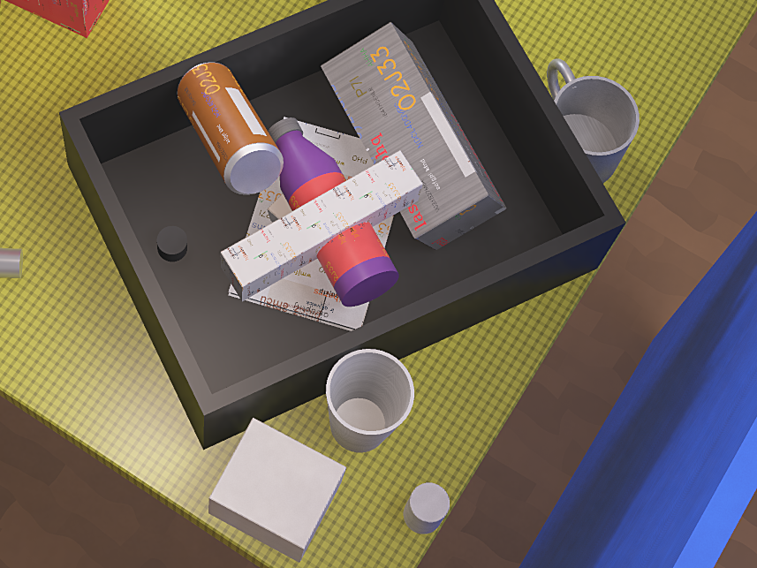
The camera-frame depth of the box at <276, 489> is 4.9 ft.
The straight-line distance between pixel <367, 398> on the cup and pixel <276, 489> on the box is 0.5 ft.
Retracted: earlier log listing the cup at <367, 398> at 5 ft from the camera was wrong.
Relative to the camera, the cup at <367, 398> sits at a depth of 5.2 ft.
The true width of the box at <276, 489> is 0.3 ft.
